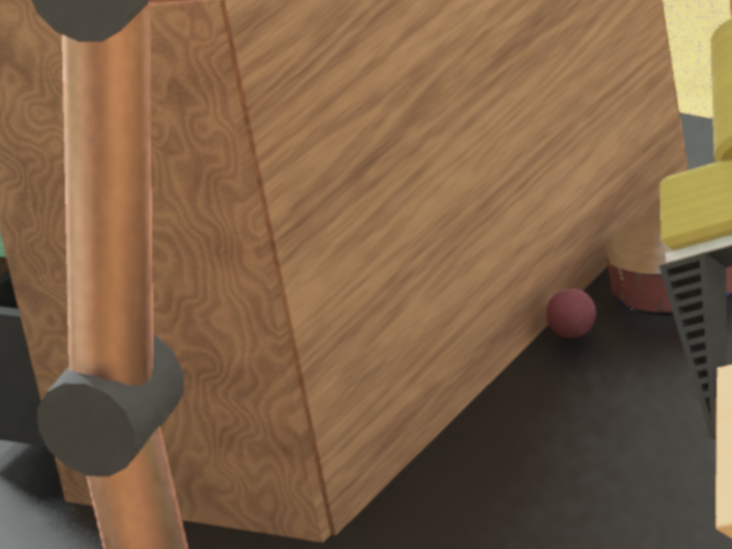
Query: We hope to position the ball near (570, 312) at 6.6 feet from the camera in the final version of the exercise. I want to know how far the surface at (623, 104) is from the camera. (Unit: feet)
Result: 7.9
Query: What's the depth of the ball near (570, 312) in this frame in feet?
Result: 7.5
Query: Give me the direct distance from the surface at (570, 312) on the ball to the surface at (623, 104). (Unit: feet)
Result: 0.5
